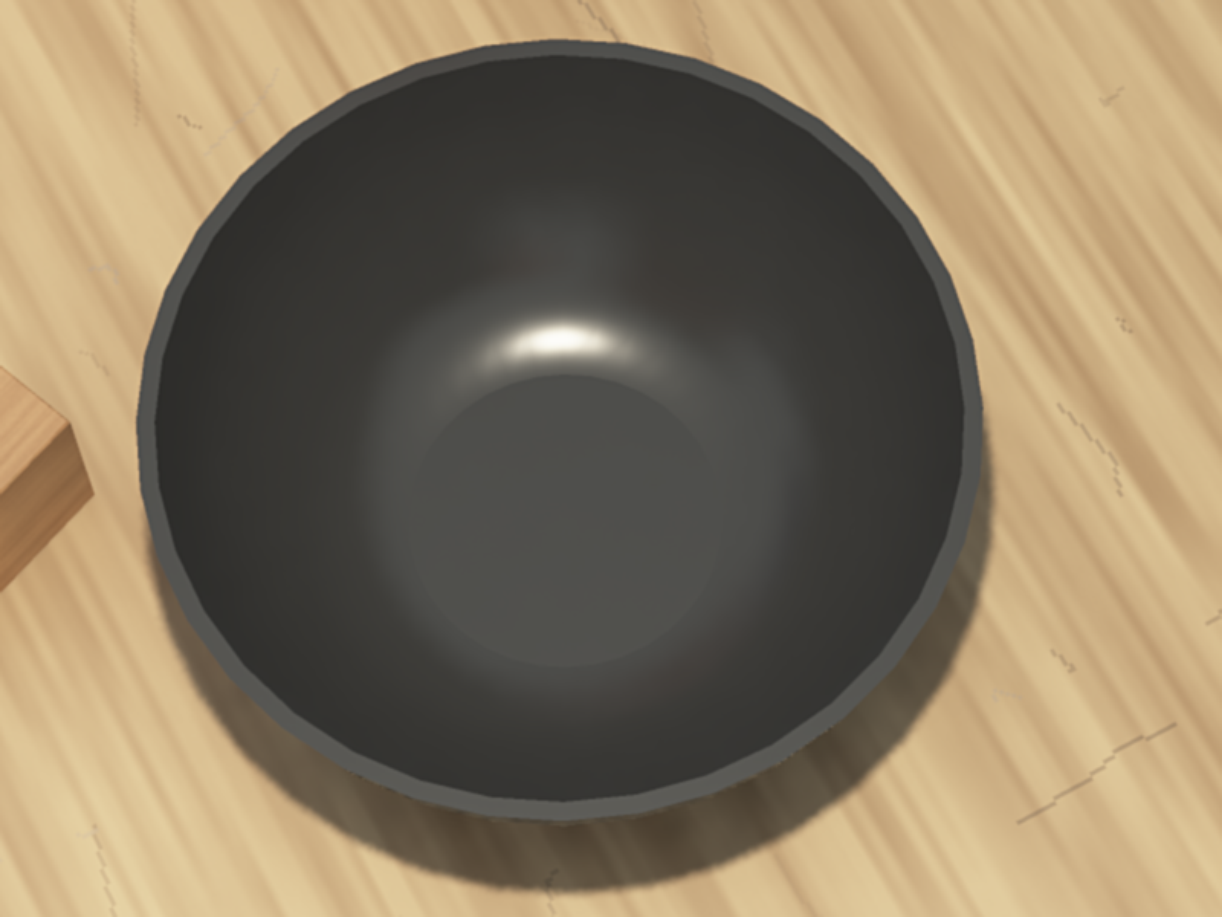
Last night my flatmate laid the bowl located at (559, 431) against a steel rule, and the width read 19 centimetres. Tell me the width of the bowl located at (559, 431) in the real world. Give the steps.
Real size = 19.0 cm (given)
There's nothing to calculate: the width is 19.0 cm.
